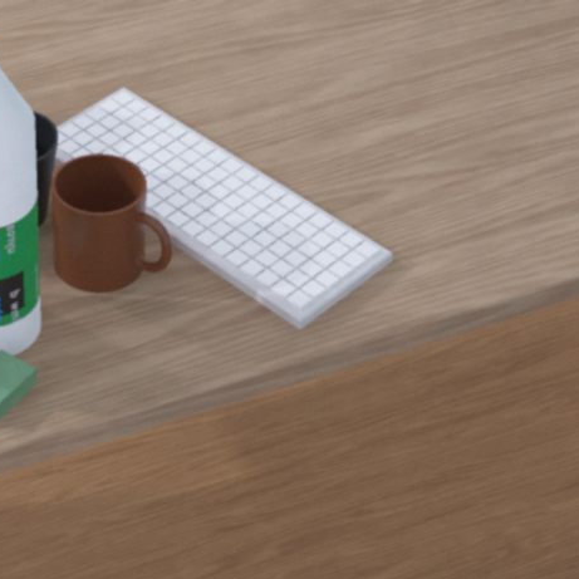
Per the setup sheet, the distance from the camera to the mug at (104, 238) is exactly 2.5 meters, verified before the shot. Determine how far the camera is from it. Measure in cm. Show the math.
Depth = 250.0 cm (given)
No estimate is needed, so the answer is 250.0 cm.
